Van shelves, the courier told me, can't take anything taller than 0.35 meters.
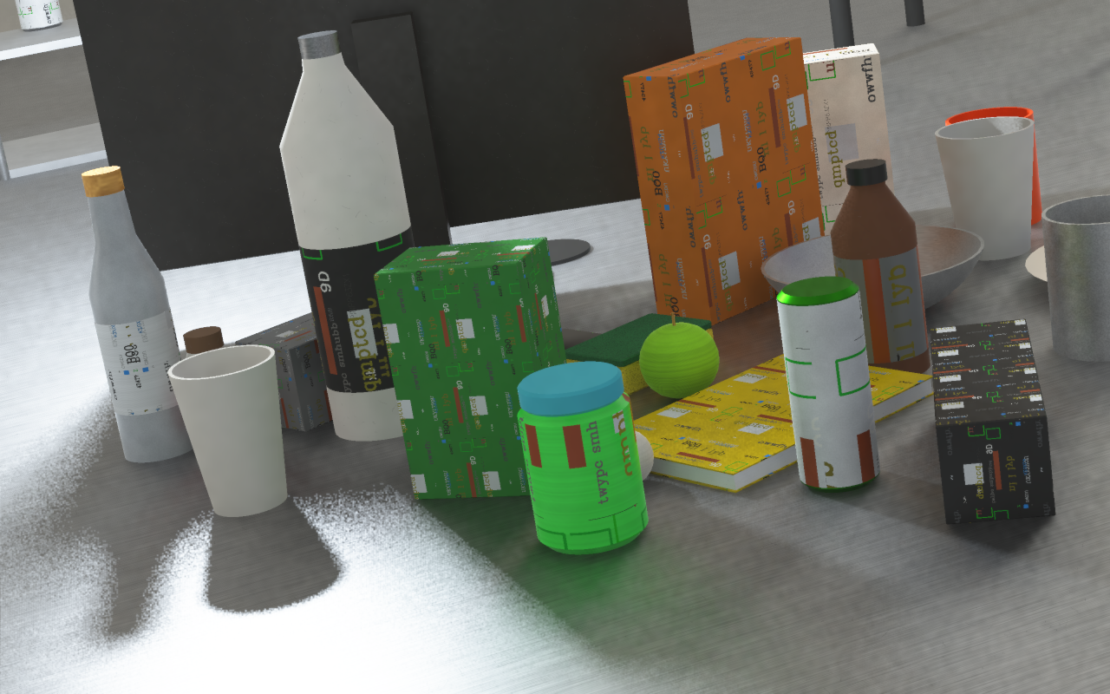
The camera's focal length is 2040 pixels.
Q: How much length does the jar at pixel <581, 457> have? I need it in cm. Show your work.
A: Distance ≈ 130.0 cm
Opposite edges: (566, 363), (597, 551)
Span in pixels = sqrt((597 - 566)^2 + (551 - 363)^2) = 191 px
Real span = distance * span in pixels / focal length = 130.0 * 191 / 2040 = 12.2 cm
